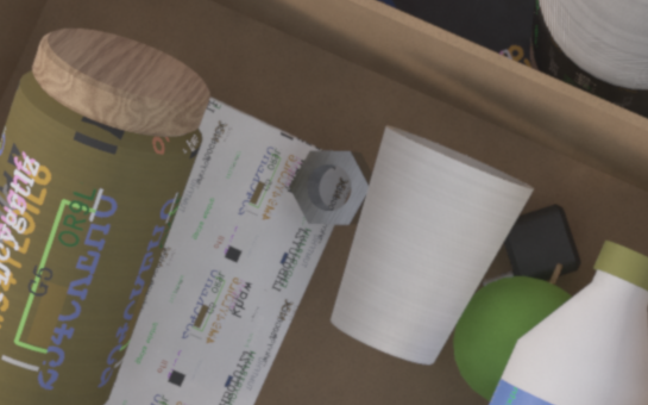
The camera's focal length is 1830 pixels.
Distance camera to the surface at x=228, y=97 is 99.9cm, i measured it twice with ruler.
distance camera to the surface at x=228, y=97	99.9cm
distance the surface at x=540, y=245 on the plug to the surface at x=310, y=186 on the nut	13.7cm
